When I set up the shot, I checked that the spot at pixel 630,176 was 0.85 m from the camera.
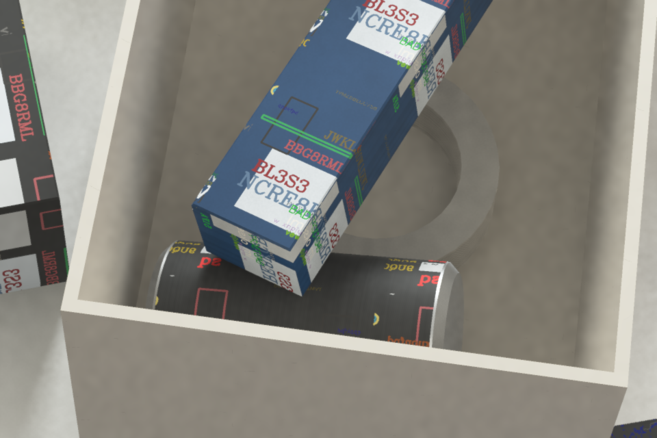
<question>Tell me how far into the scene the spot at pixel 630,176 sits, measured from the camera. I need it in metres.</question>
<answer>0.85 m.</answer>
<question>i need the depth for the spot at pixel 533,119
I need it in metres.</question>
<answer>Around 1.056 m.</answer>
